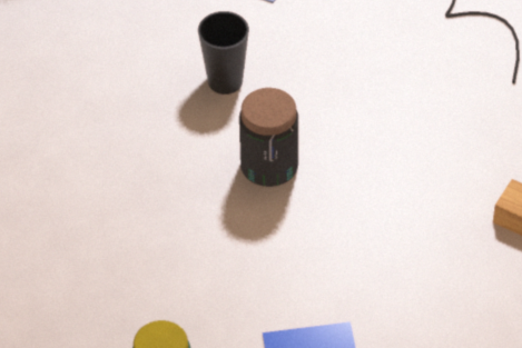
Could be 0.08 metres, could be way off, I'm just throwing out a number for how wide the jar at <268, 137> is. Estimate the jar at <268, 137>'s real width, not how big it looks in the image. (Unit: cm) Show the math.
Depth ≈ 245.6 cm
Opposite edges: (239, 137), (298, 137)
Size in pixels = 298 - 239 = 59 px
Focal length ≈ 1970 px
True size = depth * size in pixels / focal length = 245.6 * 59 / 1970 = 7.4 cm
